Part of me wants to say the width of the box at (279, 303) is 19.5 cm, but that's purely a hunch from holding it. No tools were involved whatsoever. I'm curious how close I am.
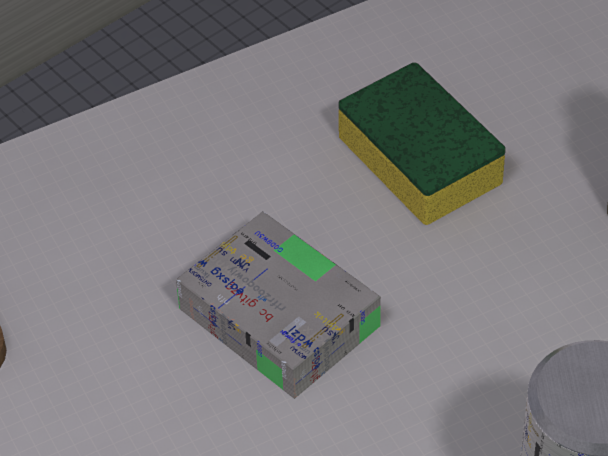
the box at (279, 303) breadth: 9.5 cm
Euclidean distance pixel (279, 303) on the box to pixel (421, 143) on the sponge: 13.9 cm
